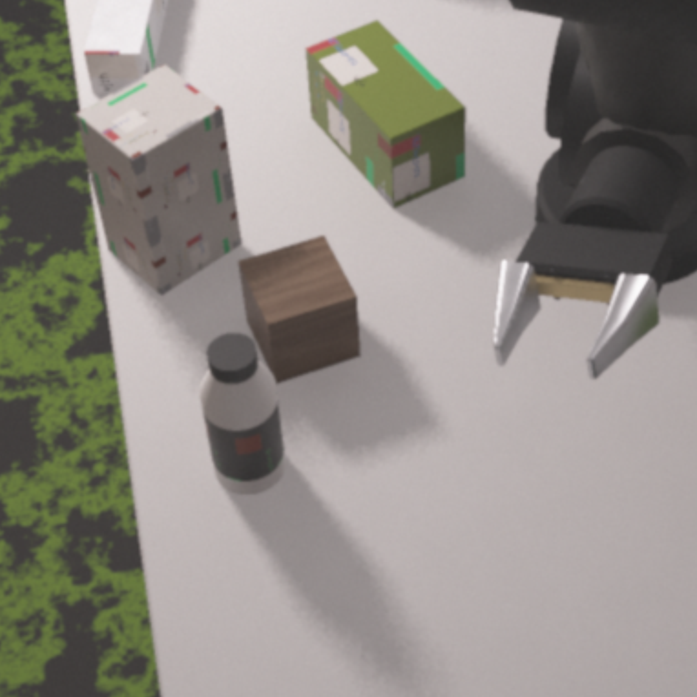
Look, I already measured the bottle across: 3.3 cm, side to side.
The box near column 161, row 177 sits 75.3 cm from the camera.
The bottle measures 3.3 cm across.
